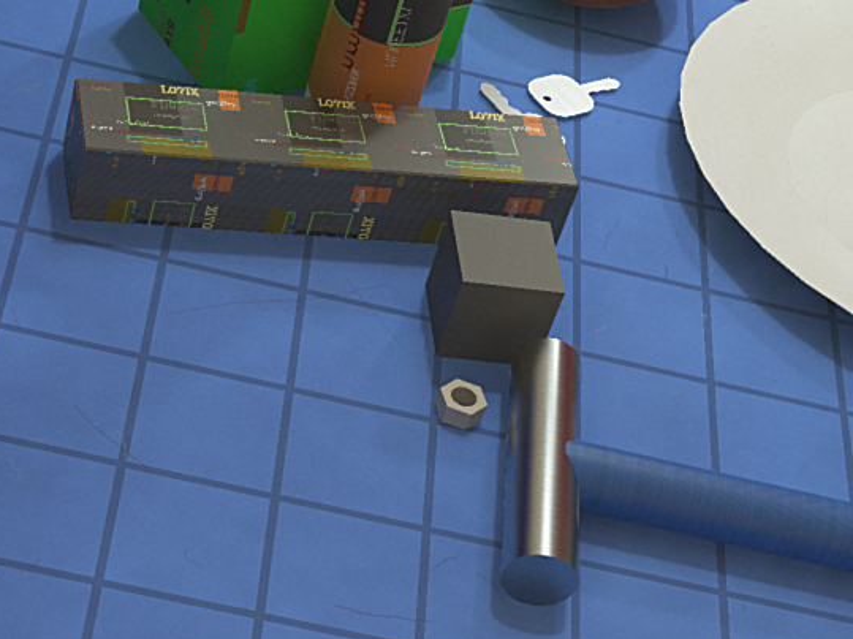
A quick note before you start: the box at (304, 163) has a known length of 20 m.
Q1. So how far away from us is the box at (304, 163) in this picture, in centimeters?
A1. ~90 cm.

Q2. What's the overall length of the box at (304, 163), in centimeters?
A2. Roughly 20 cm. The 20 m figure must have the wrong number or unit.

